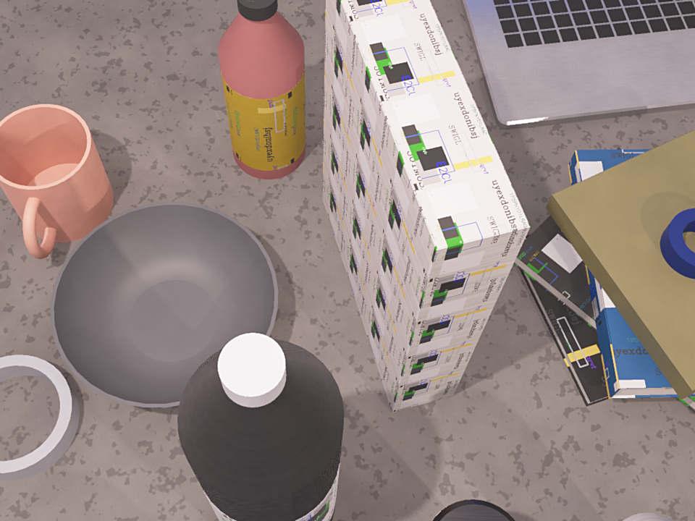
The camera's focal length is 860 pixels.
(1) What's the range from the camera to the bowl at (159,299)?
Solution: 73.4 cm
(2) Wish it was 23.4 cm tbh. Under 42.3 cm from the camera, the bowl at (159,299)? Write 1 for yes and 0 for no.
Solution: 0
